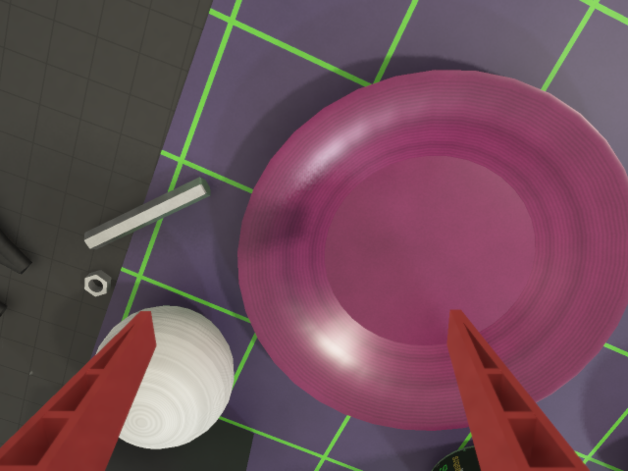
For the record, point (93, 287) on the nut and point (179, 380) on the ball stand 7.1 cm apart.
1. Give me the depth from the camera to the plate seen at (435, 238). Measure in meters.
0.231
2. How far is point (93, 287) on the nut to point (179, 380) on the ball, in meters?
0.071
